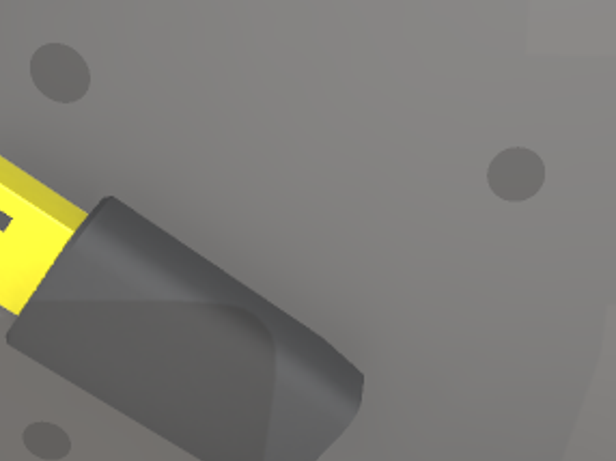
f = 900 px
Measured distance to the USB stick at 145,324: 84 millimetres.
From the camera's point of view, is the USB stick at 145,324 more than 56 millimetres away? yes
